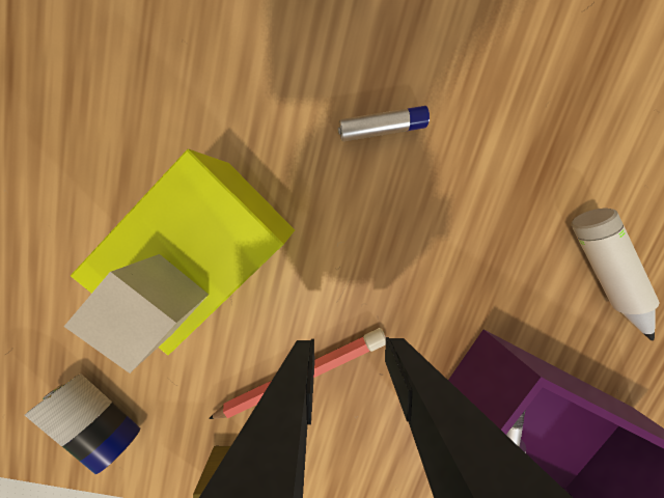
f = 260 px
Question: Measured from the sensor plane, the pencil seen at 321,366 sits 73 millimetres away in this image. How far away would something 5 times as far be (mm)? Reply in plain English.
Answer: Going by the figure you gave, it's 365 millimetres.

